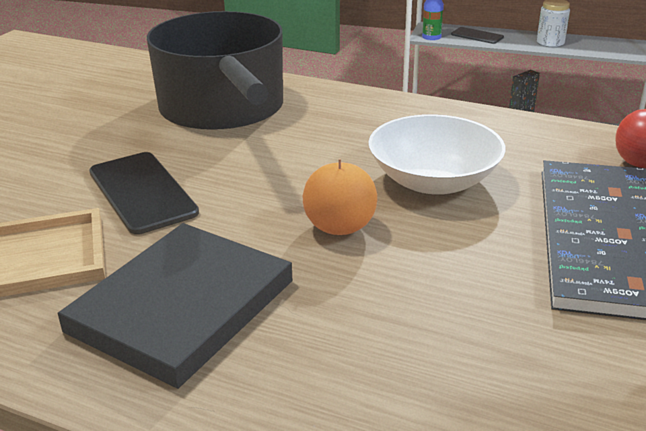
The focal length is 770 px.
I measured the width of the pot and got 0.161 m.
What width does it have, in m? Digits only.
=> 0.161
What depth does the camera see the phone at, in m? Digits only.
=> 0.805
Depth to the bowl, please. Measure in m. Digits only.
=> 0.871
